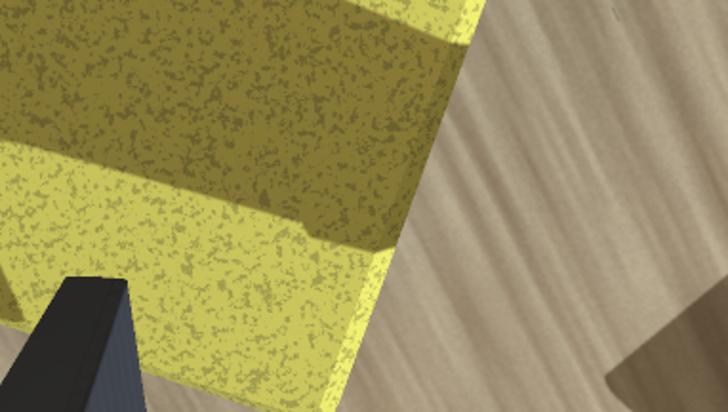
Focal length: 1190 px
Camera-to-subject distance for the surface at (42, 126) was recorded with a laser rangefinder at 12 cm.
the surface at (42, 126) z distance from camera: 12 cm
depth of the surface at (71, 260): 12 cm
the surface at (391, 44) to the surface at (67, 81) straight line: 3 cm
